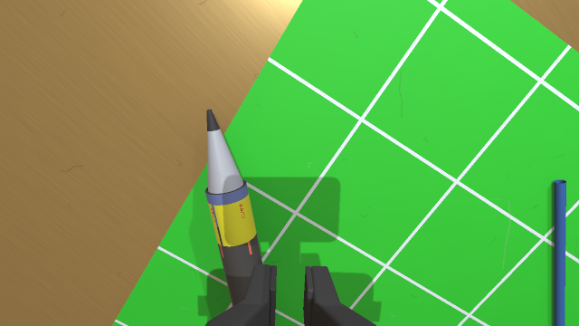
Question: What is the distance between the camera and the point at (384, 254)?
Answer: It's about 0.168 m away.

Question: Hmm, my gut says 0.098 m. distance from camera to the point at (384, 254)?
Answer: Looks like 0.168 m.

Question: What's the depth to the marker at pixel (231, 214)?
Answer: Maybe 0.145 m.

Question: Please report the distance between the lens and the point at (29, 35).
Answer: It's 0.143 m away.

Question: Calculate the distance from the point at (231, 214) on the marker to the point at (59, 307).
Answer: 0.117 m or so.

